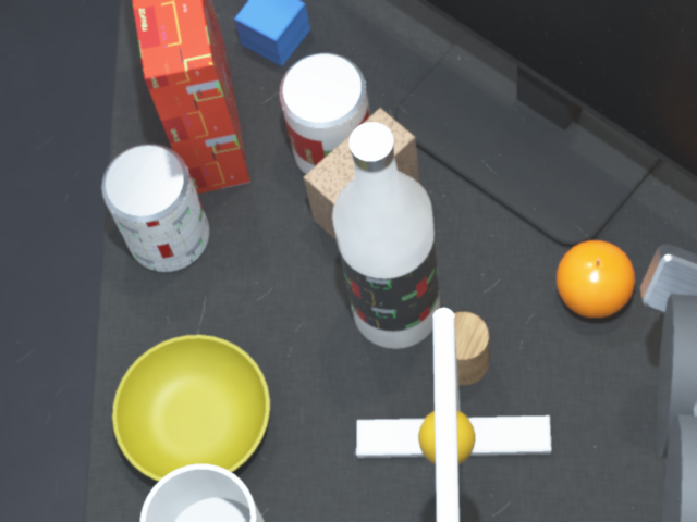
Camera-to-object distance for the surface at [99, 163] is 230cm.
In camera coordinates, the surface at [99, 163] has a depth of 230cm.
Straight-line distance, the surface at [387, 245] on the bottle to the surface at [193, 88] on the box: 21.5cm.
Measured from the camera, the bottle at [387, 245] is 111.7cm away.
